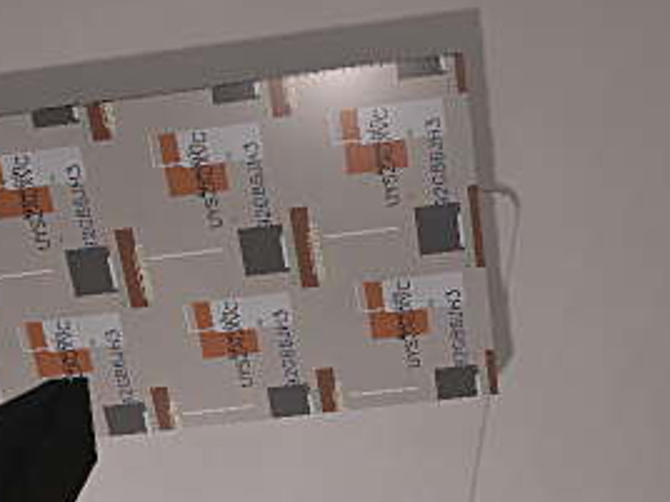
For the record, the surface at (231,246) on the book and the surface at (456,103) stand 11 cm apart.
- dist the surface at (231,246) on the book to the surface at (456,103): 11 cm
